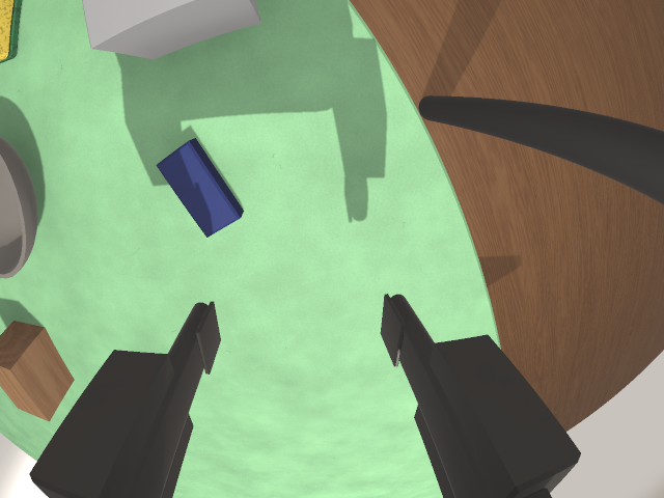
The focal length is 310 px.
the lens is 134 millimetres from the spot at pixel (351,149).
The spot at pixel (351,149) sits 134 millimetres from the camera.
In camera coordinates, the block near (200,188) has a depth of 123 millimetres.
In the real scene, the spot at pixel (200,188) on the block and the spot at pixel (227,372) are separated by 132 millimetres, point to point.
